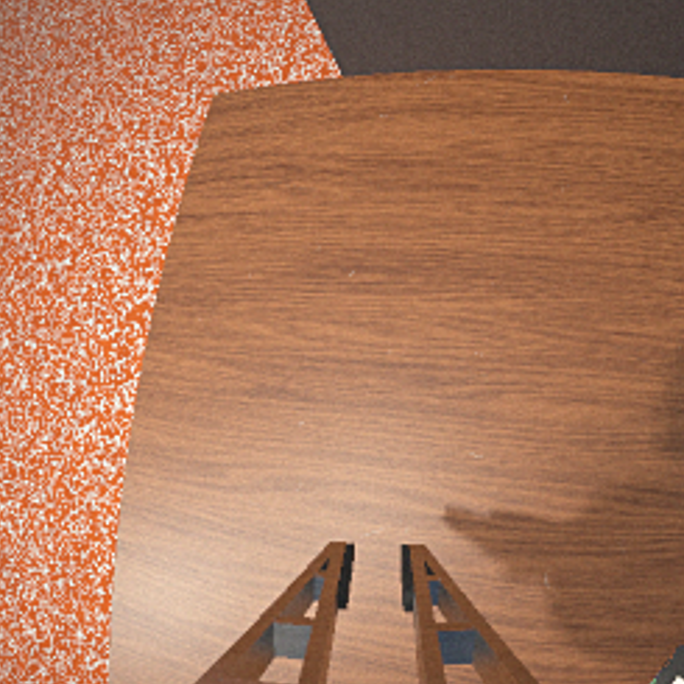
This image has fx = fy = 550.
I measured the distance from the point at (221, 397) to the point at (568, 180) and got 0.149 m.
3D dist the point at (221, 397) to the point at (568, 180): 0.149 m
